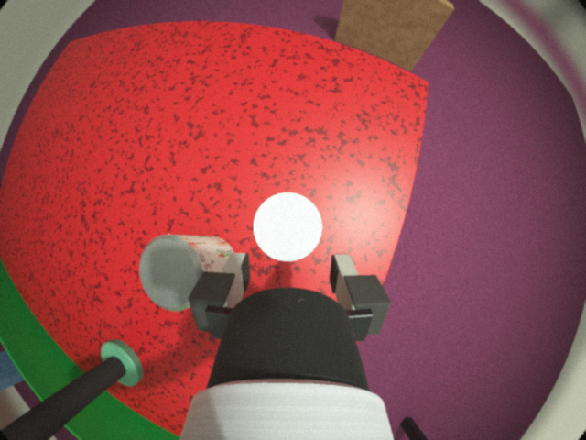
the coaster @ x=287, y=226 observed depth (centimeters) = 28
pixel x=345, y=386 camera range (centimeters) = 5
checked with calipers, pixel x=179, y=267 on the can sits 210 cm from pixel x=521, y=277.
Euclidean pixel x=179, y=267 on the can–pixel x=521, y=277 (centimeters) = 210
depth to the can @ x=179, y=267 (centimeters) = 16
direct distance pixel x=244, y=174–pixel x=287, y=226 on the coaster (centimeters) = 9
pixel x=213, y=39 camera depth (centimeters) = 32
